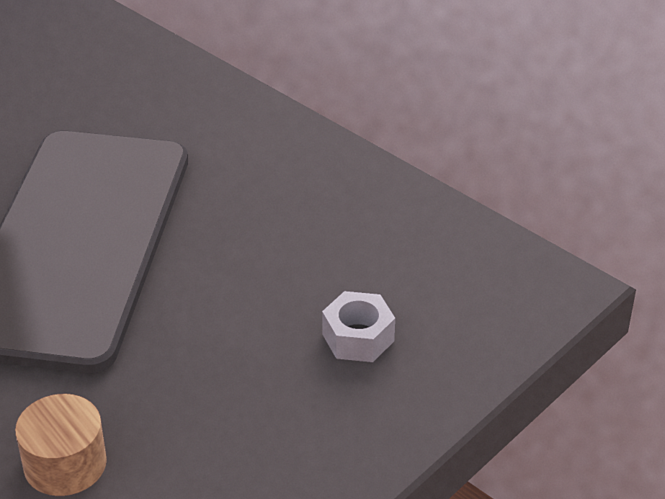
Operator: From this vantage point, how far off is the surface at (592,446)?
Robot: 46.4 inches
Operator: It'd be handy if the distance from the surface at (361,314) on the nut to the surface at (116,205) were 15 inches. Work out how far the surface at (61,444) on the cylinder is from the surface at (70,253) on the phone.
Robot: 4.7 inches
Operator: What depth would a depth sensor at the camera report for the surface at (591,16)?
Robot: 37.3 inches
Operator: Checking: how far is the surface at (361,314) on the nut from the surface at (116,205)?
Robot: 5 inches
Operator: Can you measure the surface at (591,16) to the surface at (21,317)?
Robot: 19.5 inches
